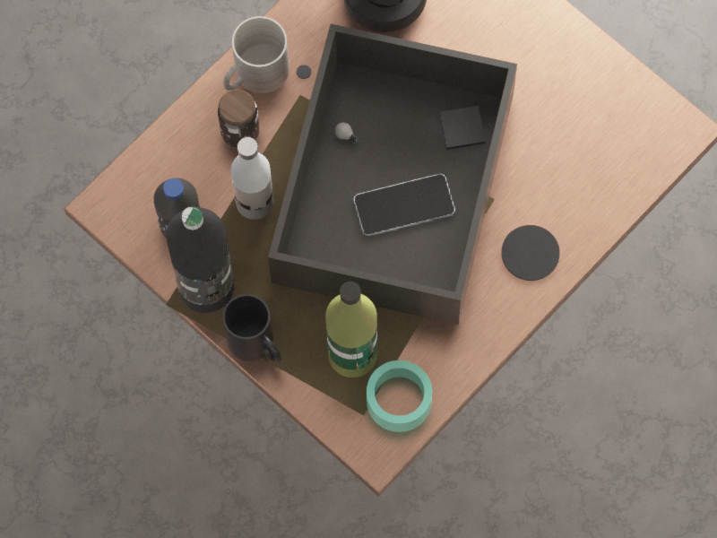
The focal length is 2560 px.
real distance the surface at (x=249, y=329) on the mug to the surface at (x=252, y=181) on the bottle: 0.8 ft.
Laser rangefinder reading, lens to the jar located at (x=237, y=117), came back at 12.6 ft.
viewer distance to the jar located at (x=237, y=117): 12.6 ft.
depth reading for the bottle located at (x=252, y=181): 12.3 ft.
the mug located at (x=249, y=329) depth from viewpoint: 12.6 ft.
